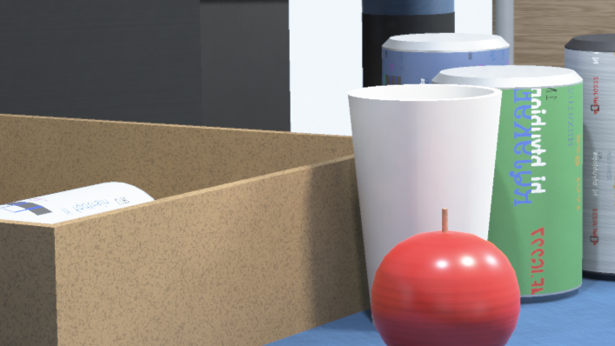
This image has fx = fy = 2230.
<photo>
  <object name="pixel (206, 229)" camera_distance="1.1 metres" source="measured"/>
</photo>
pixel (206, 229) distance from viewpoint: 1.1 metres.
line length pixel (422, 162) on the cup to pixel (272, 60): 0.458 metres.
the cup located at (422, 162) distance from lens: 1.151 metres.
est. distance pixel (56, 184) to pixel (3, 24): 0.667 metres.
